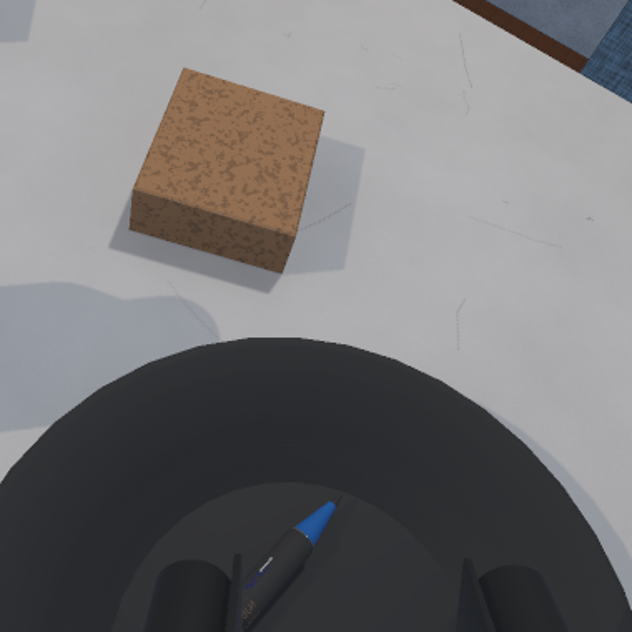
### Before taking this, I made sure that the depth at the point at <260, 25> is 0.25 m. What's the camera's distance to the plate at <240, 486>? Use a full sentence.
Along the camera's viewing axis, the plate at <240, 486> is 0.16 m out.

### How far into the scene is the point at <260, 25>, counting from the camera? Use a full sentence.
The point at <260, 25> has a depth from the camera of 0.25 m.

